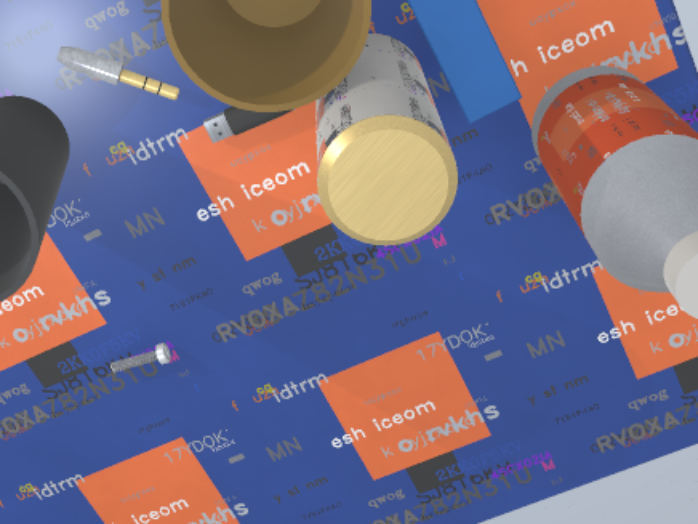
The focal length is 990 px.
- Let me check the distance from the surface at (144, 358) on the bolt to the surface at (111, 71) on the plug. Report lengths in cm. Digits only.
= 16.5
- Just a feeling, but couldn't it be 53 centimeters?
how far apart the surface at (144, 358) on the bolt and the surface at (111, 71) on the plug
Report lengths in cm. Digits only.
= 16.5
